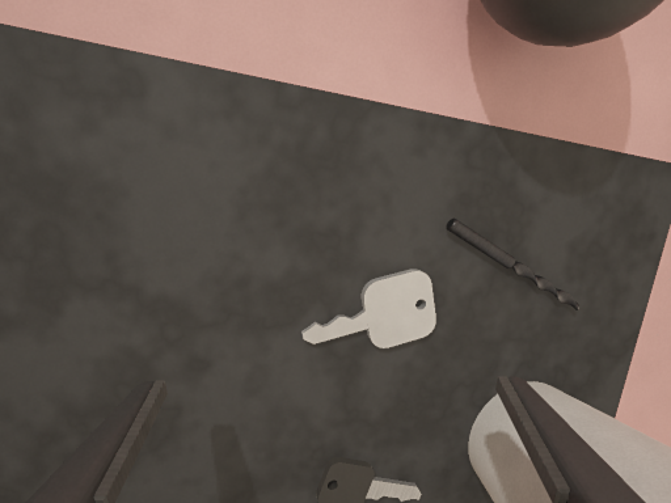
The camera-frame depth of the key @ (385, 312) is 15 cm.
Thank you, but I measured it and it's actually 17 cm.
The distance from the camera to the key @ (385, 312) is 17 cm.
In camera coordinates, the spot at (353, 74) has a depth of 15 cm.
